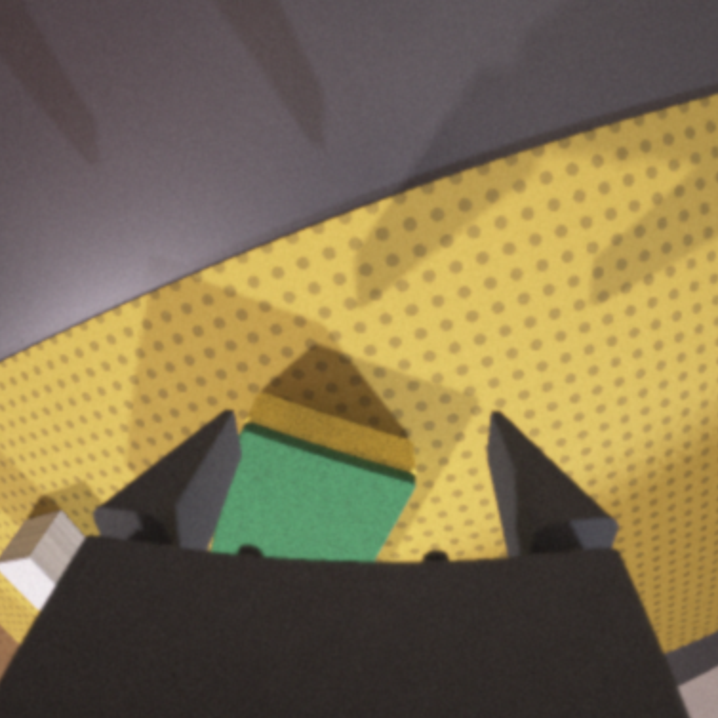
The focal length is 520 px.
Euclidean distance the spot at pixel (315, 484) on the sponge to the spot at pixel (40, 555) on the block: 0.152 metres
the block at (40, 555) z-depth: 0.209 metres
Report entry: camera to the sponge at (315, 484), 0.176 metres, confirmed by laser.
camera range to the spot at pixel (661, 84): 0.132 metres
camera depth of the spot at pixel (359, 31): 0.134 metres
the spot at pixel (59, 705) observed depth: 0.055 metres
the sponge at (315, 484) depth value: 0.176 metres
